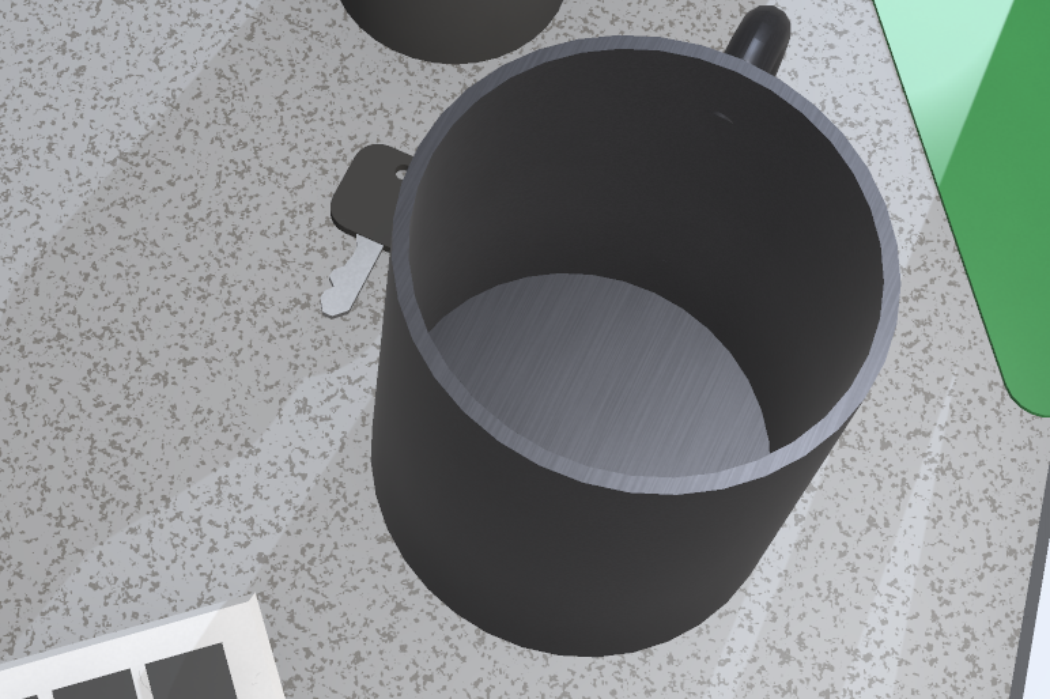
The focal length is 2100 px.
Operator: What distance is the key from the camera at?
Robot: The key sits 48.4 cm from the camera.
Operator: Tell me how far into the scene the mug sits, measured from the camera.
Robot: The mug is at a depth of 47.1 cm.
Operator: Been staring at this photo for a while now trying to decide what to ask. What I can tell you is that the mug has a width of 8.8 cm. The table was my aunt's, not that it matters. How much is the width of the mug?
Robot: The mug measures 8.8 cm across.
